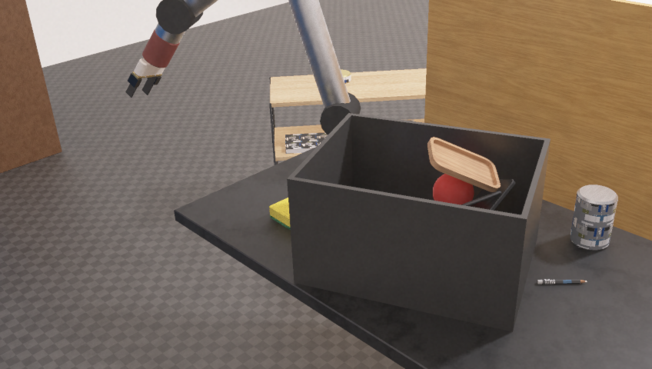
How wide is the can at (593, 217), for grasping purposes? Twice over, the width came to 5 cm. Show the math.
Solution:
Real span = 5.0 cm (as stated)
So the width is 5.0 cm.
